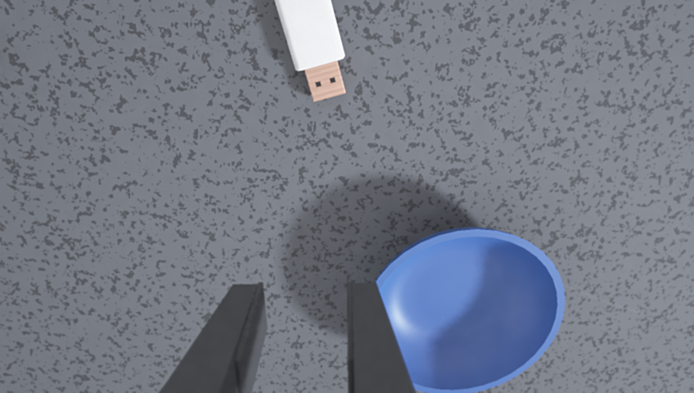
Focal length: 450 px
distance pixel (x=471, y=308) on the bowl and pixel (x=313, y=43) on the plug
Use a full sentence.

Measured point to point, pixel (x=471, y=308) on the bowl and pixel (x=313, y=43) on the plug are 134mm apart.

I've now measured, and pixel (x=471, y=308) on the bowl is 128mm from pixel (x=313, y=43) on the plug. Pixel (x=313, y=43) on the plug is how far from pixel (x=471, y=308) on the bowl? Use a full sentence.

The segment joining pixel (x=471, y=308) on the bowl and pixel (x=313, y=43) on the plug has a length of 128mm.

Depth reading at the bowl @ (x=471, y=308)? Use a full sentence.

The camera sees the bowl @ (x=471, y=308) at a depth of 195mm.

